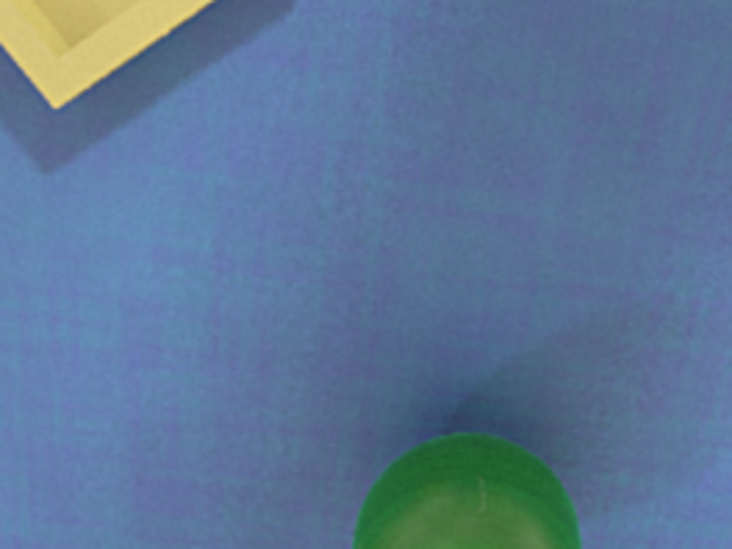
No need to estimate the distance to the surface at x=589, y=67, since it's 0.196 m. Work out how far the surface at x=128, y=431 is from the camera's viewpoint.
about 0.241 m
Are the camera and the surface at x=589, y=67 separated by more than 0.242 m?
no
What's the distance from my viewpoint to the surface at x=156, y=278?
about 0.224 m
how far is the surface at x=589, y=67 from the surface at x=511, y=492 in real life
about 0.088 m
